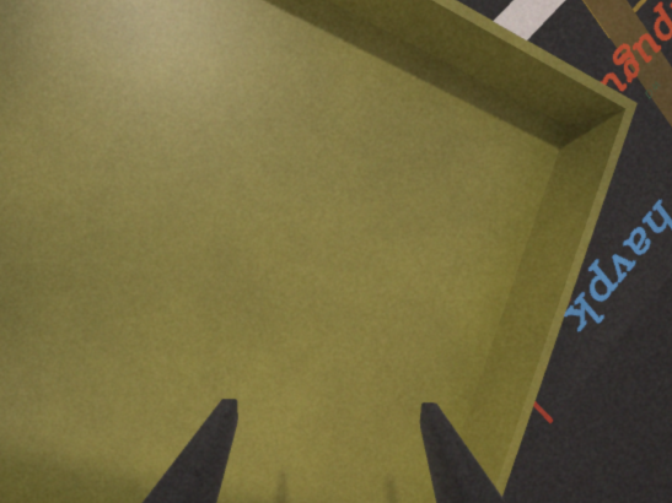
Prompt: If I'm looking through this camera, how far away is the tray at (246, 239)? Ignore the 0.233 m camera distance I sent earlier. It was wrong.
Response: 0.206 m.

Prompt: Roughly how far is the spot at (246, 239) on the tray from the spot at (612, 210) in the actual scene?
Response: 0.218 m.

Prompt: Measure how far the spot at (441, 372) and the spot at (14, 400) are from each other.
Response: 0.203 m.

